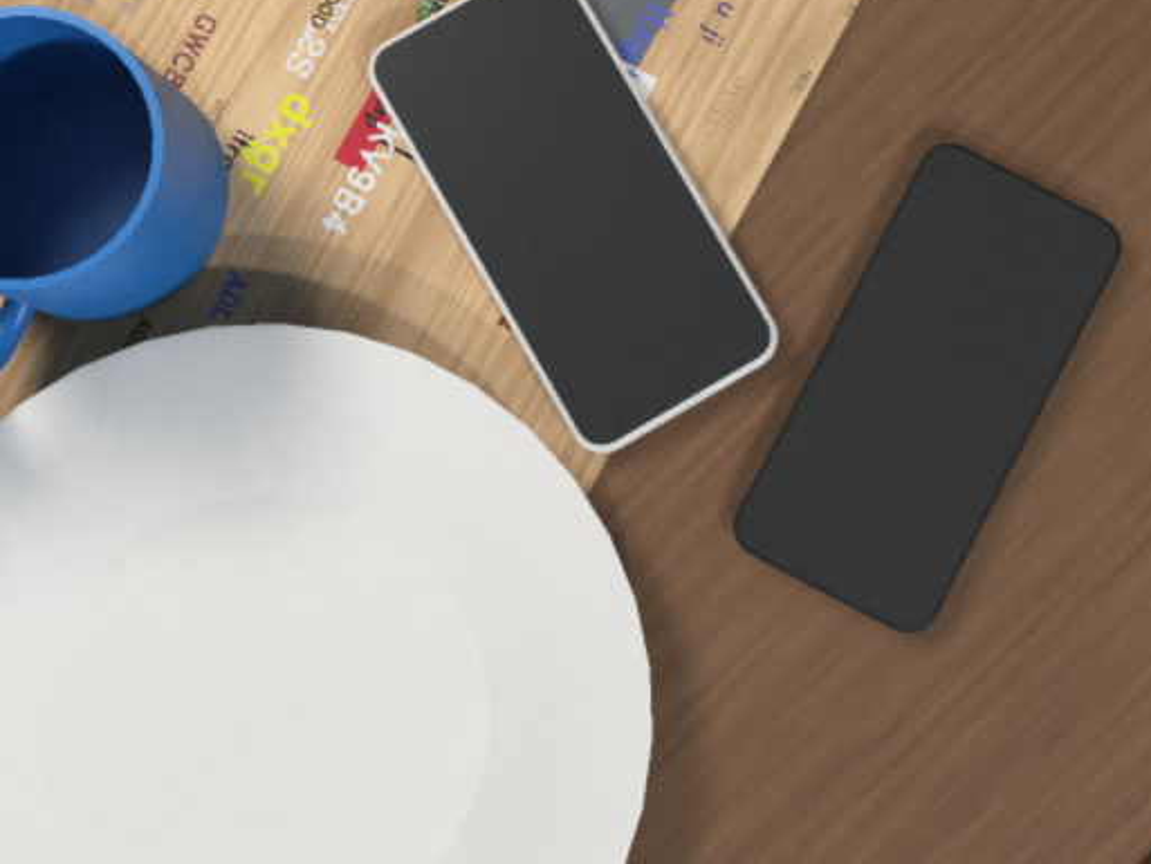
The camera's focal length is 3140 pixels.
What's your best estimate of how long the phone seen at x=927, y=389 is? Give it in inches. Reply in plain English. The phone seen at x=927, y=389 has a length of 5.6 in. According to the information above, 5.6 in.
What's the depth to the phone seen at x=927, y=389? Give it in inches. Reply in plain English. That's 38.2 in.
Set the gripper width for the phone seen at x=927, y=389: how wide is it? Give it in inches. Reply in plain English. 2.7 in wide.
